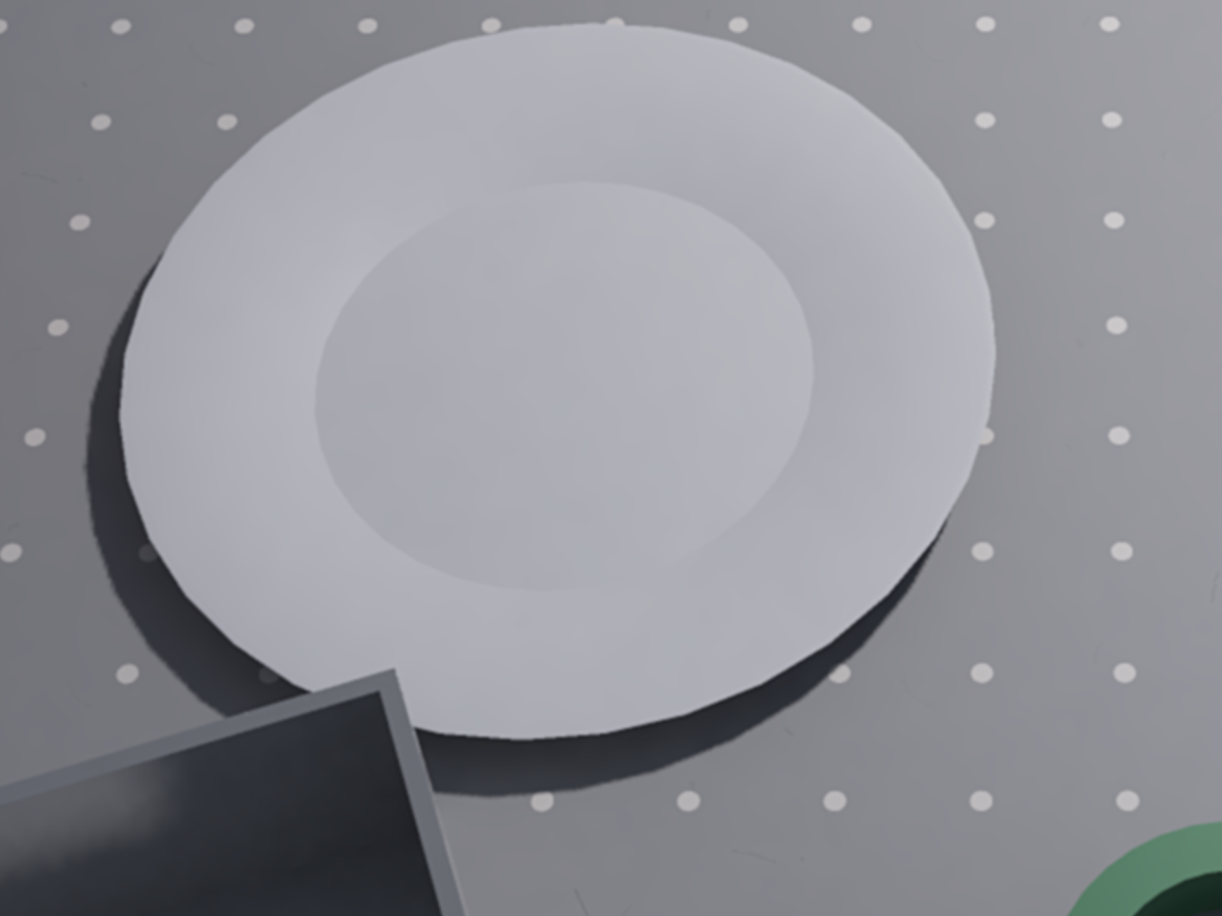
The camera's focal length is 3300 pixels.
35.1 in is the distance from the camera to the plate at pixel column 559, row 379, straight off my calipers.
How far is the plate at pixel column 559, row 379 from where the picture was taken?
35.1 in
